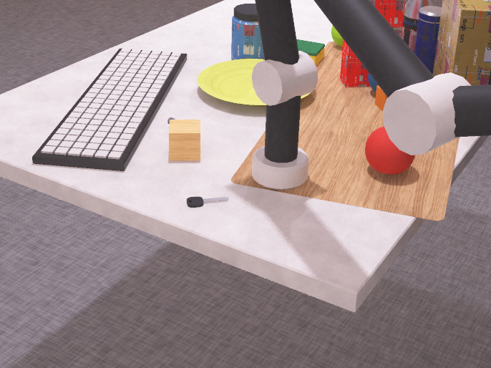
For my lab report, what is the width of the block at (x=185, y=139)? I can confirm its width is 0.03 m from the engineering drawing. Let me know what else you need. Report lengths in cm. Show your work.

Physical span = 3.0 cm (given)
No estimate is needed, so the answer is 3.0 cm.
